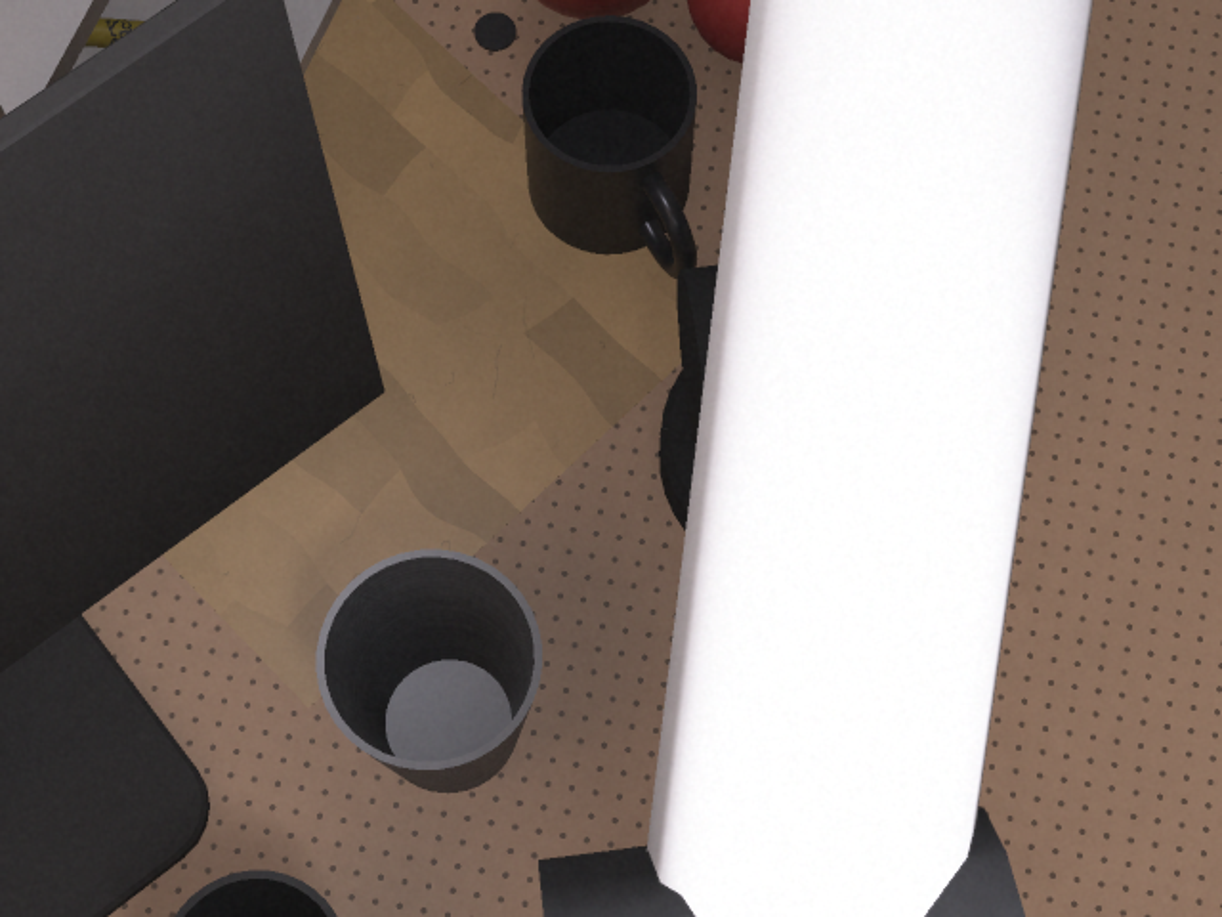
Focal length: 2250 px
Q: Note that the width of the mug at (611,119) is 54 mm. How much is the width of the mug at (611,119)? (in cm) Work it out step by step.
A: Physical size = 5.4 cm (from the question)
There's nothing to calculate: the width is 5.4 cm.
